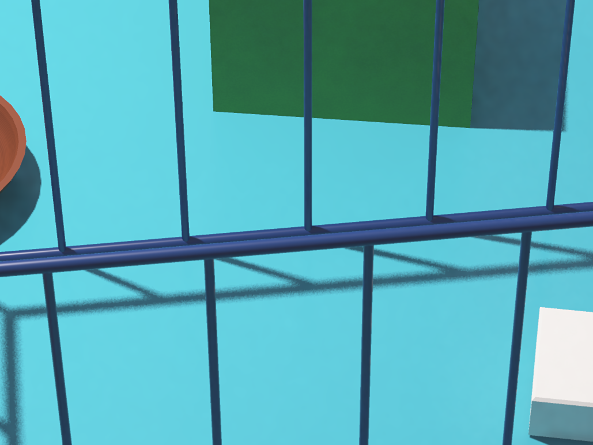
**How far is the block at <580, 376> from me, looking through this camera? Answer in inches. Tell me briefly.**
About 30.4 in.

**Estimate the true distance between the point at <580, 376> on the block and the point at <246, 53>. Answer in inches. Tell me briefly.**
Approximately 8 in.

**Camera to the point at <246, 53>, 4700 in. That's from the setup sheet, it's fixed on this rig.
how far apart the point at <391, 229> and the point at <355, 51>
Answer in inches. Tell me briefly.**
approx 9.4 in

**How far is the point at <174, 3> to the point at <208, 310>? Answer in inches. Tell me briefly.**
~5.8 in

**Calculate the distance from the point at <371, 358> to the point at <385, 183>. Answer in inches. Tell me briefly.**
Estimated: 3.7 in.

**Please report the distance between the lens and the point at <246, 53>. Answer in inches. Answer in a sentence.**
It looks closer to 34.8 in, so I'd double-check that 4700 in.

